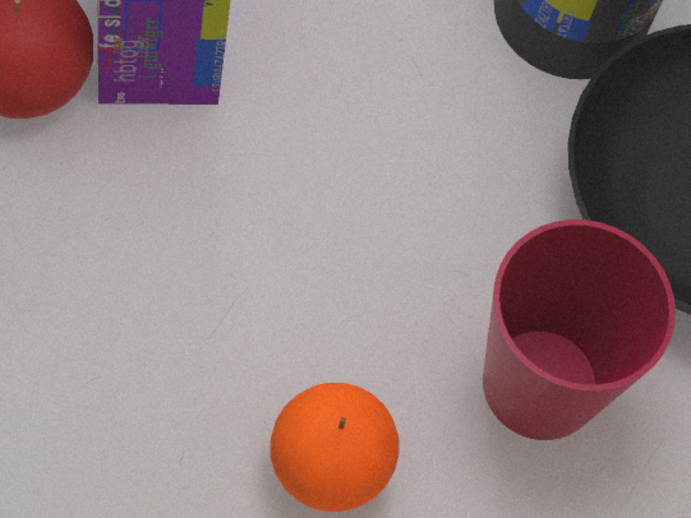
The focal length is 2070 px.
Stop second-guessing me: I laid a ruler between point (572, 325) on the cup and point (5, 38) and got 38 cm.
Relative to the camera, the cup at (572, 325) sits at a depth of 126.2 cm.
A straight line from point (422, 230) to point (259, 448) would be 17.7 cm long.
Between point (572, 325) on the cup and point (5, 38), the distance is 38 cm.
